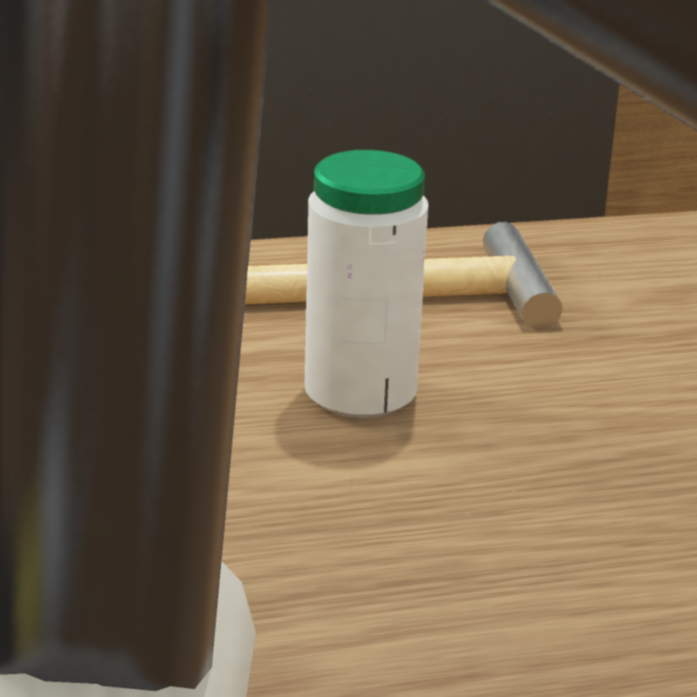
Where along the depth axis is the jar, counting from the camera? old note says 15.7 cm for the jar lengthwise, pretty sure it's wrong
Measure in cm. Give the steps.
True size: about 15.2 cm
Endpoints: (363, 417), (369, 150)
Size in the image = sqrt((369 - 363)^2 + (417 - 150)^2) = 267 px
Focal length: about 1710 px
Depth = focal length * true size / size in the image = 1710 * 15.2 / 267 = 97.3 cm
